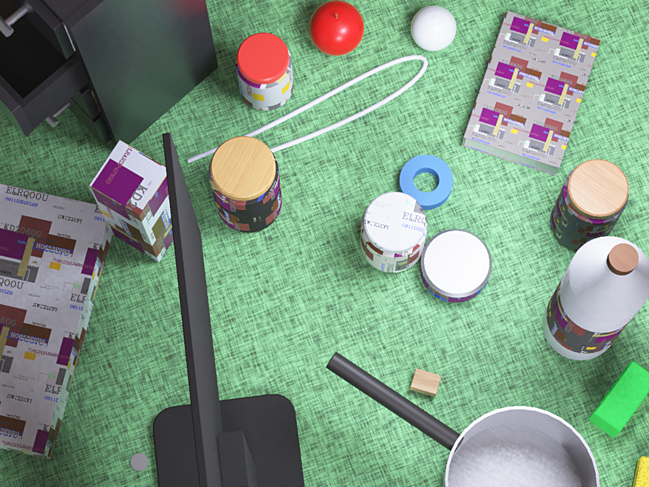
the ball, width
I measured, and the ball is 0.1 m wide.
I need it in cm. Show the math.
Actual size = 10.0 cm (from the question)
No estimate is needed, so the answer is 10.0 cm.
